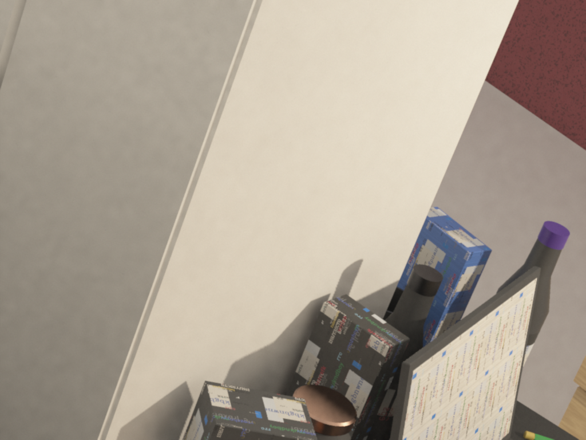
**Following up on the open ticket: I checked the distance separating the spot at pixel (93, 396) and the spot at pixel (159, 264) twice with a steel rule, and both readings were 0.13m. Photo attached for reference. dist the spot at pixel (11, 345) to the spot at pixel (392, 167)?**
0.36m

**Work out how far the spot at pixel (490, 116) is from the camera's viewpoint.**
4.4m

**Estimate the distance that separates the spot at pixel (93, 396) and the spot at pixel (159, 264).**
0.13m

